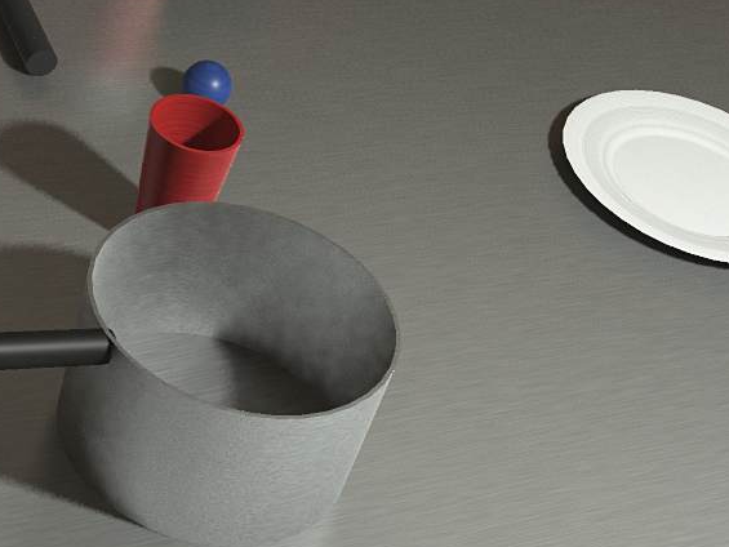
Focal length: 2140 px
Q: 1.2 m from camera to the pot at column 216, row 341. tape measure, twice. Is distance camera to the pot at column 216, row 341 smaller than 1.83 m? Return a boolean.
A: True
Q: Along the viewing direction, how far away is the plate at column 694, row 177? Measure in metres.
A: Approximately 1.47 m.
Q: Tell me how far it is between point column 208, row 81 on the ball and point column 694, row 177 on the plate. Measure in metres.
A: Approximately 0.35 m.
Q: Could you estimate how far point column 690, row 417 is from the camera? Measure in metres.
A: Approximately 1.27 m.
